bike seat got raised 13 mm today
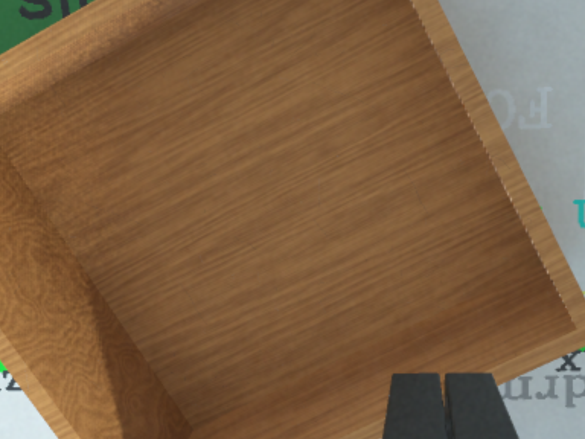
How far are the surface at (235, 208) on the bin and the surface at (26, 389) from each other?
approximately 91 mm
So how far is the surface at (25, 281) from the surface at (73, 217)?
approximately 35 mm
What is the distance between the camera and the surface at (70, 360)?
approximately 256 mm
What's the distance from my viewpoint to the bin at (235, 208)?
approximately 268 mm
